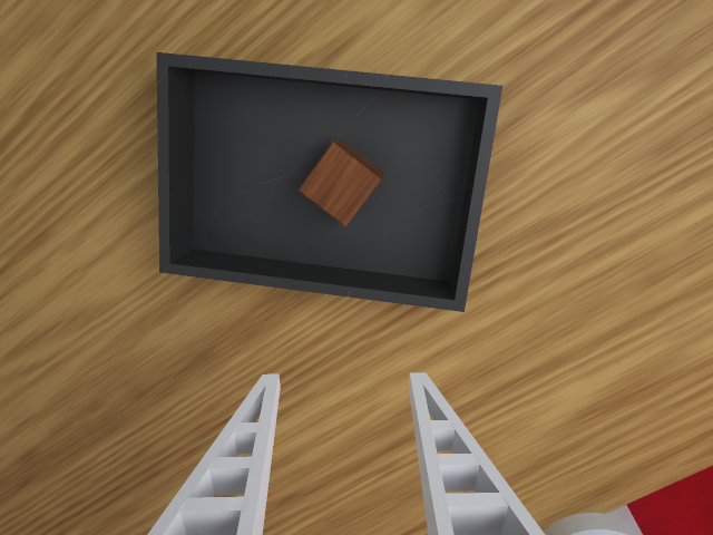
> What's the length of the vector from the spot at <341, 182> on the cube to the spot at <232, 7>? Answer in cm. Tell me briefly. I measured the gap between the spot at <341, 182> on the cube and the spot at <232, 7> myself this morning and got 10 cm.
It comes to 10 centimeters.
